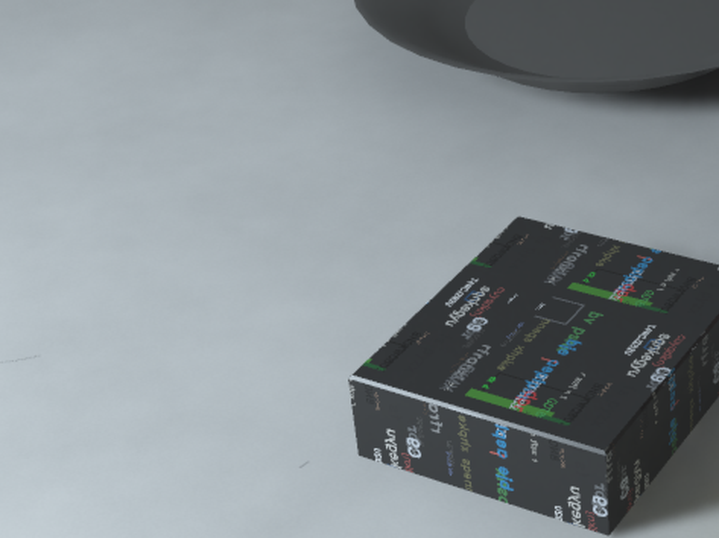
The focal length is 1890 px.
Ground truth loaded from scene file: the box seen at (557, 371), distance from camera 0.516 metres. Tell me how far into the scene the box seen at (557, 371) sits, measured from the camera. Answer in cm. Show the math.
Distance from the camera ≈ 51.6 cm (given)
No estimate is needed, so the answer is 51.6 cm.
